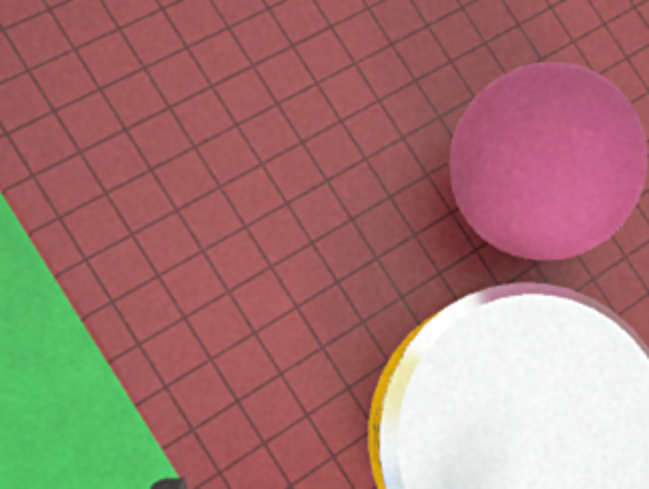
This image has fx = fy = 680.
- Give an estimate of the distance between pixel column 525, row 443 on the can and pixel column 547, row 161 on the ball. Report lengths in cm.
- ~7.3 centimeters
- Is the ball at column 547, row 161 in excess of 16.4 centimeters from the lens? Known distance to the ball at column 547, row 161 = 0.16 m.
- No
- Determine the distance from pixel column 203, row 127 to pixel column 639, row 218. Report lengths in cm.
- ~14.2 centimeters
